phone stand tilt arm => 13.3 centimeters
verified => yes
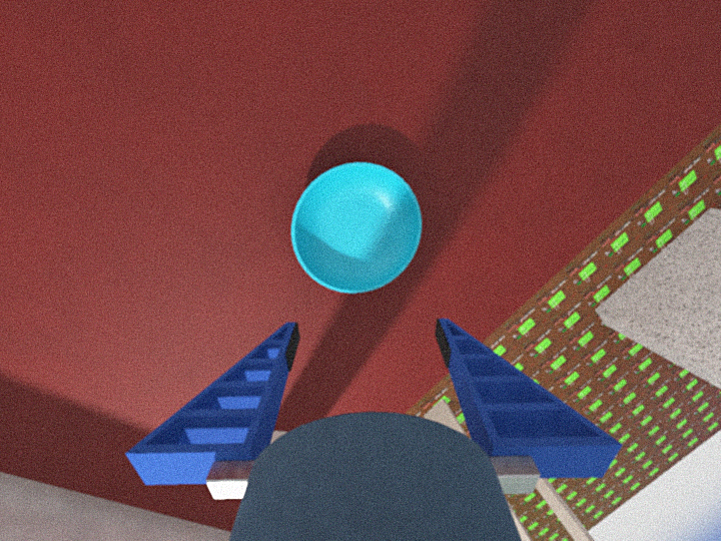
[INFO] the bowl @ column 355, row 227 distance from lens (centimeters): 32.1
